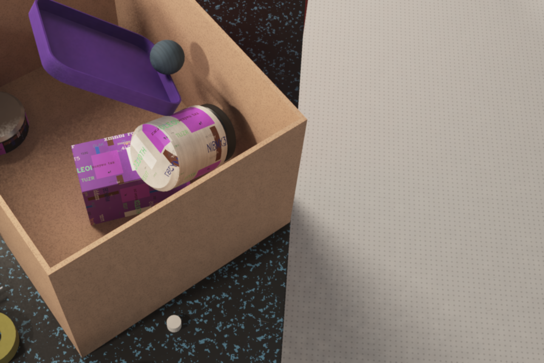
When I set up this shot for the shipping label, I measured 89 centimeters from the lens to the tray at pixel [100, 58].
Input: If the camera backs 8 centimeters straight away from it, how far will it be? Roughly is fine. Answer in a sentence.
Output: That comes to 97 centimeters.
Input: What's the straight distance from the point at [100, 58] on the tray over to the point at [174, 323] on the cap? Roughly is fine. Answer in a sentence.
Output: Between the point at [100, 58] on the tray and the point at [174, 323] on the cap, the distance is 31 centimeters.
